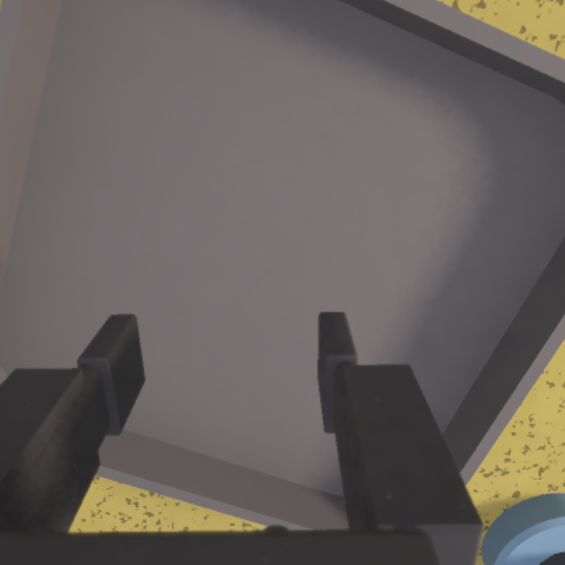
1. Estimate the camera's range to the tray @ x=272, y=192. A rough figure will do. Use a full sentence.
The depth at the tray @ x=272, y=192 is 22 centimeters.
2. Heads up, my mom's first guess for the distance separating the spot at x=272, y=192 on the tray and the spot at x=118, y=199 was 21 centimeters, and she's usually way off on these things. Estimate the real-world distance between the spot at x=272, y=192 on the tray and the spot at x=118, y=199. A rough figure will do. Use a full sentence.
A straight line from the spot at x=272, y=192 on the tray to the spot at x=118, y=199 would be 8 centimeters long.
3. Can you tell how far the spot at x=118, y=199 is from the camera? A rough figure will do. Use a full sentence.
In camera coordinates, the spot at x=118, y=199 has a depth of 22 centimeters.
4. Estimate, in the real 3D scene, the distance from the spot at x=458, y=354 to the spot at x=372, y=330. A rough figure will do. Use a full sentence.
Measured in 3D, the distance from the spot at x=458, y=354 to the spot at x=372, y=330 is 5 centimeters.
